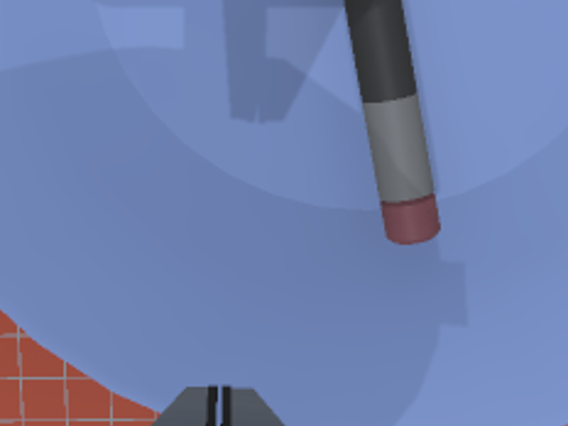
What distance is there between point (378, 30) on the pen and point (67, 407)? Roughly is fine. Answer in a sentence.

The 3D distance between point (378, 30) on the pen and point (67, 407) comes to 10 cm.

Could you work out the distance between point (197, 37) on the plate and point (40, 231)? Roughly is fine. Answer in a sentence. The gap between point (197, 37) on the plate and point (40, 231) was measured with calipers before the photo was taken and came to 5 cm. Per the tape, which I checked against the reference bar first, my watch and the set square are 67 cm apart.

The direct distance between point (197, 37) on the plate and point (40, 231) works out to 5 cm.

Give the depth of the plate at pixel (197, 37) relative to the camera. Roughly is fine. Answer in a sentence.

The distance between the lens and the plate at pixel (197, 37) is 20 cm.

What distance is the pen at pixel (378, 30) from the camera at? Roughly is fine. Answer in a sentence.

The distance from the camera to the pen at pixel (378, 30) is 18 cm.

